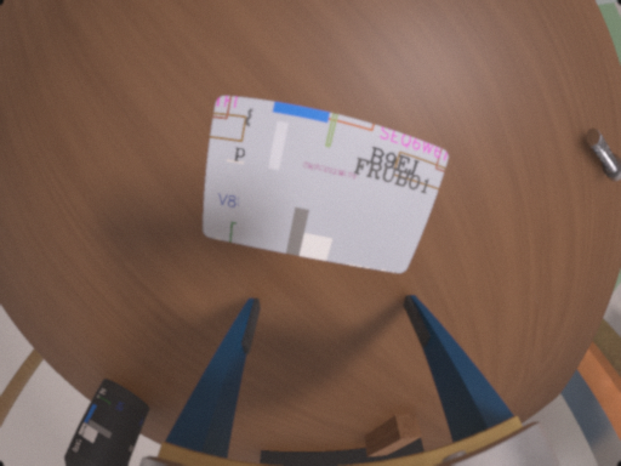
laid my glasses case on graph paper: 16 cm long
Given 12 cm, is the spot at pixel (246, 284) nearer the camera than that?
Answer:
yes
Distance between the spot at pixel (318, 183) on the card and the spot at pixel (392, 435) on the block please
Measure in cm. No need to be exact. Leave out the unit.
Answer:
23
